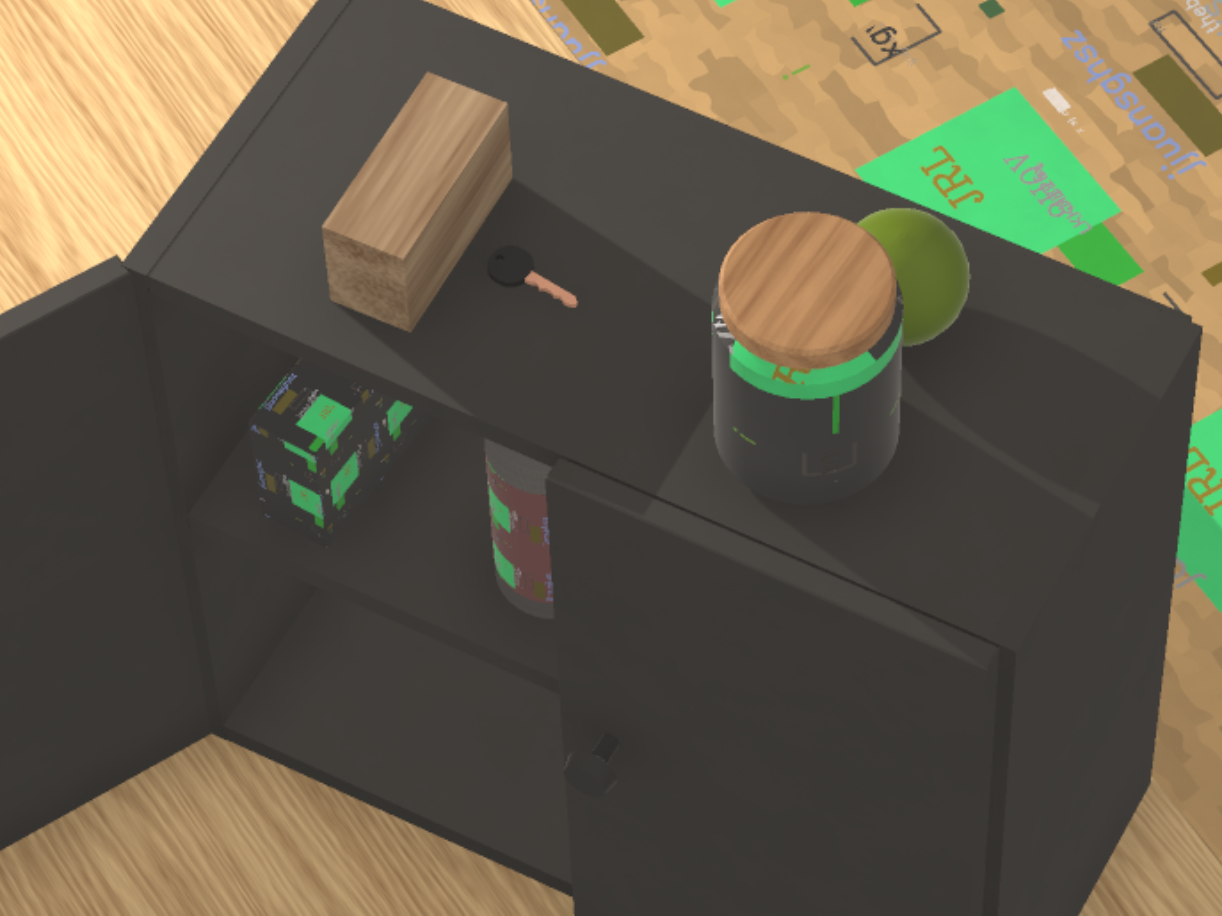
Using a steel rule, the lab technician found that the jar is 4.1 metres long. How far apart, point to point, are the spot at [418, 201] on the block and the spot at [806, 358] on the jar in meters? 0.24 metres.
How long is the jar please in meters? About 0.14 metres, going by the photo. Is 4.1 metres a typo?
